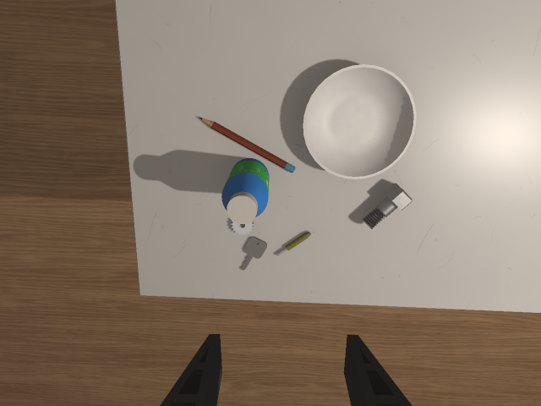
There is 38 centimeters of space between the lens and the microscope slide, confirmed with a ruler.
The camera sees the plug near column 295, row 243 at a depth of 49.7 centimeters.
